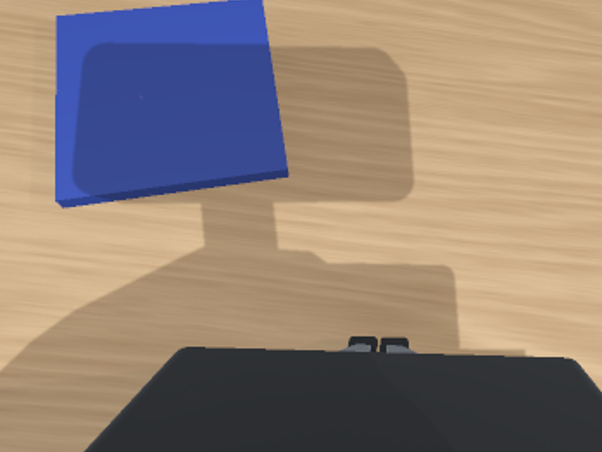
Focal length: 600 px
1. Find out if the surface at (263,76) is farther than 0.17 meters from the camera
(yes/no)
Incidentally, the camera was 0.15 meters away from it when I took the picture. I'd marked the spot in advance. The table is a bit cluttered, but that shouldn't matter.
No
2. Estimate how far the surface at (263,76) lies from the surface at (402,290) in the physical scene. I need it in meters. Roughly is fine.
It comes to 0.06 meters.
